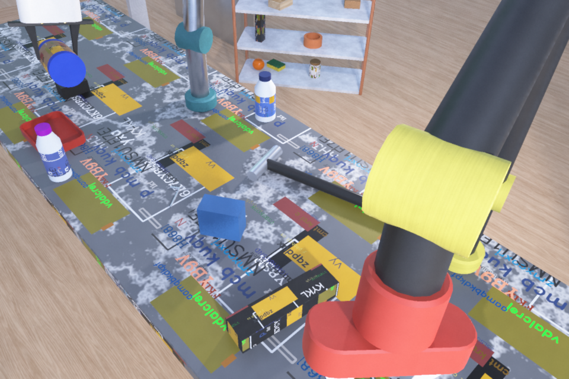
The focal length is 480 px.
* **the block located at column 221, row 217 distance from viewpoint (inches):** 36
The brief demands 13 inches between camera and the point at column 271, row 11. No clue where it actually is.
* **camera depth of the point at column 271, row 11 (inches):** 98
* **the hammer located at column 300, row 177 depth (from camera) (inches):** 42
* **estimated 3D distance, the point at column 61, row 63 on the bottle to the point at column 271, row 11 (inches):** 75
